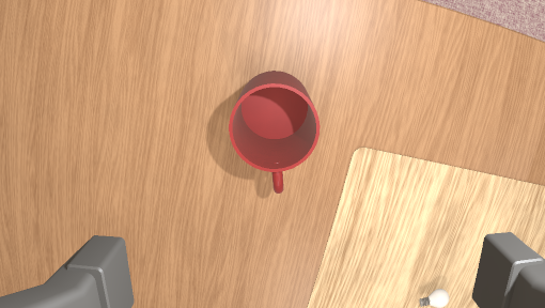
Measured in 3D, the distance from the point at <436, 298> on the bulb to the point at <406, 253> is 7.9 cm.
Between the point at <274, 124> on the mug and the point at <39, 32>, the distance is 30.2 cm.
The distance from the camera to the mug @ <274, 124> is 46.9 cm.
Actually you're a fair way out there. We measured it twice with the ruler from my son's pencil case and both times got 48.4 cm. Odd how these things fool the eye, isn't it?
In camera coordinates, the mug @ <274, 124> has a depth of 48.4 cm.
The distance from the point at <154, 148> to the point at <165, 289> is 20.3 cm.
